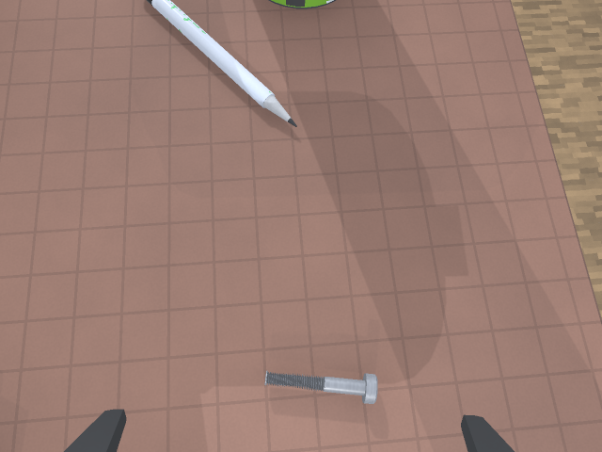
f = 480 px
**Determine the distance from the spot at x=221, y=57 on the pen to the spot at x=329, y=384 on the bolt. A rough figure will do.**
About 14 centimetres.

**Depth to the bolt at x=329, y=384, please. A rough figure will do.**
About 16 centimetres.

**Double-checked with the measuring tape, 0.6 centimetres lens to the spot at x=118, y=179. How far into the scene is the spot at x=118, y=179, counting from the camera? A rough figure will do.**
It looks closer to 19 centimetres, so I'd double-check that 0.6 centimetres.

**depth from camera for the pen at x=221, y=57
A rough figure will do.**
About 20 centimetres.

